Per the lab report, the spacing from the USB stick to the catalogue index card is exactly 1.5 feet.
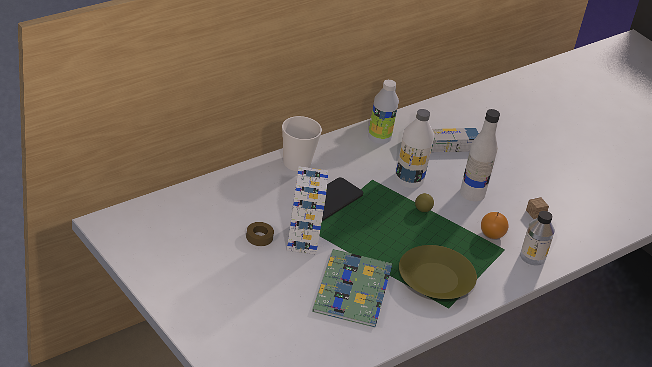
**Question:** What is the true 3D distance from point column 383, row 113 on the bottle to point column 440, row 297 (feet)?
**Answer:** 1.8

